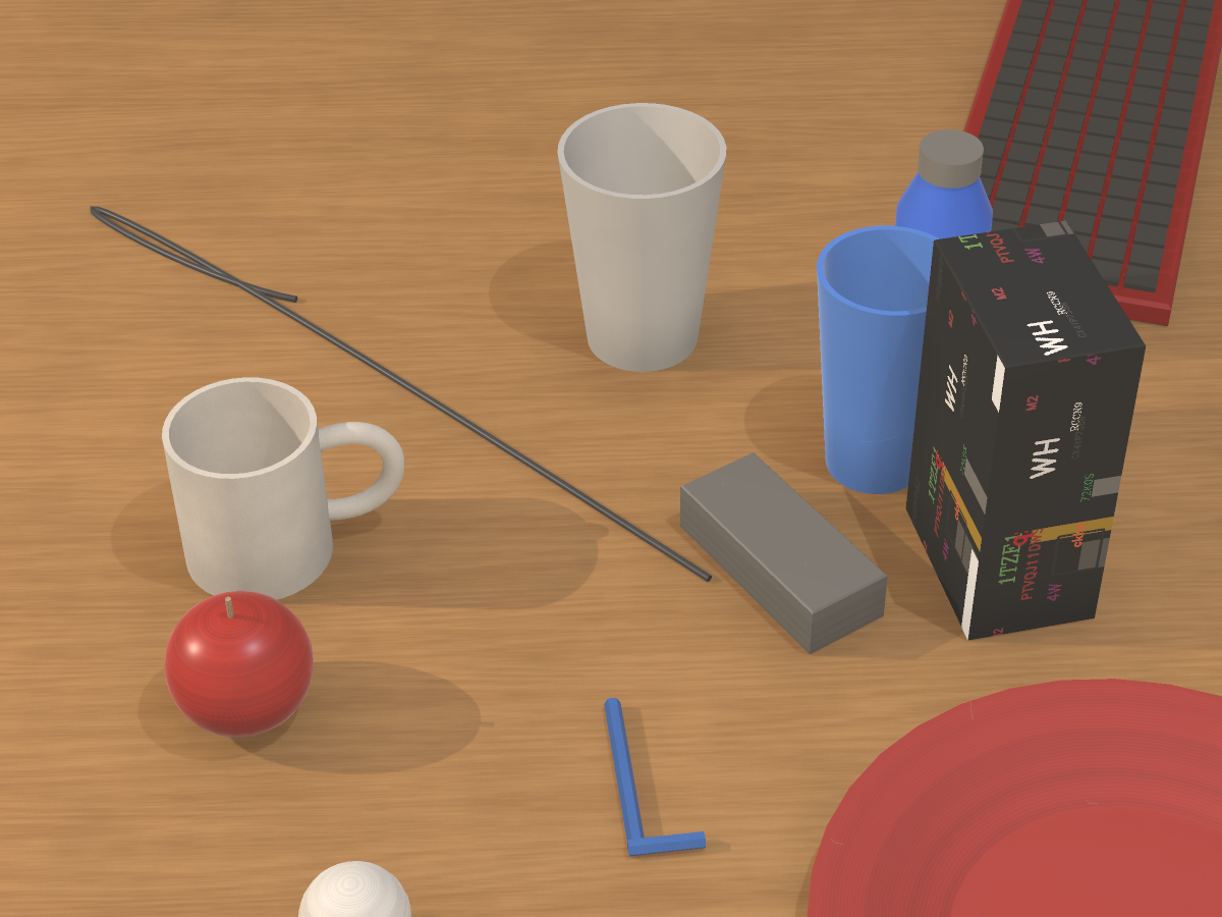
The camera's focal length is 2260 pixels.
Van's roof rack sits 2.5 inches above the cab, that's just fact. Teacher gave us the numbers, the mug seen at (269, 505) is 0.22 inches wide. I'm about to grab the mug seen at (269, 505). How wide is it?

That 0.22 inches doesn't fit this picture. I'd estimate 4 inches.

